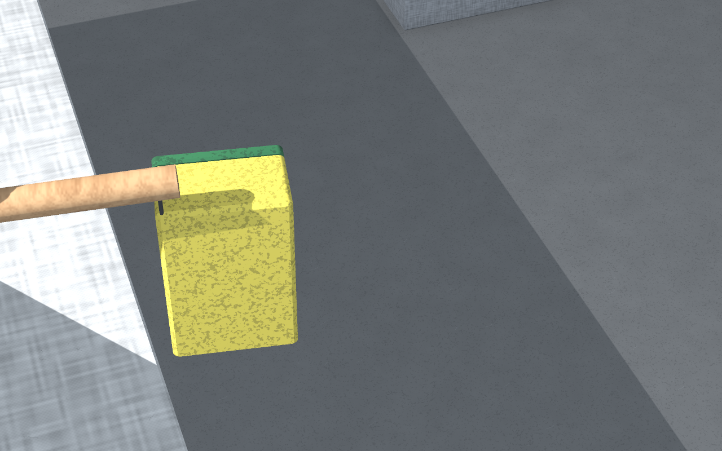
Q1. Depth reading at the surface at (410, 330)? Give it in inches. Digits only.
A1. 78.7

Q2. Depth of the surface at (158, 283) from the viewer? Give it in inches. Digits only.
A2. 81.7

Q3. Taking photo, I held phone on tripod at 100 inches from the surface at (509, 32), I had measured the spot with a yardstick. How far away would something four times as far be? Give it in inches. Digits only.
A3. 400

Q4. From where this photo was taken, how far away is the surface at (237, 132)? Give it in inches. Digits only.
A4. 90.6

